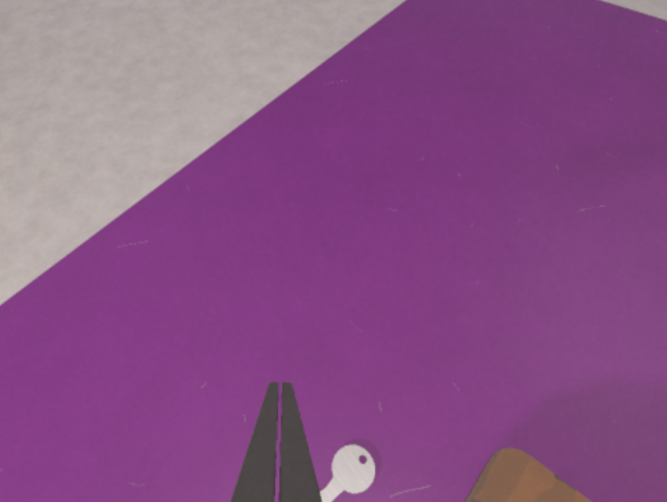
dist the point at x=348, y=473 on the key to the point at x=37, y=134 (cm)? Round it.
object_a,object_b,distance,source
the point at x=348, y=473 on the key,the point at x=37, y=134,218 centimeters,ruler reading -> 218
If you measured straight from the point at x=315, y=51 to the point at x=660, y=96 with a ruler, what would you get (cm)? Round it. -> 198
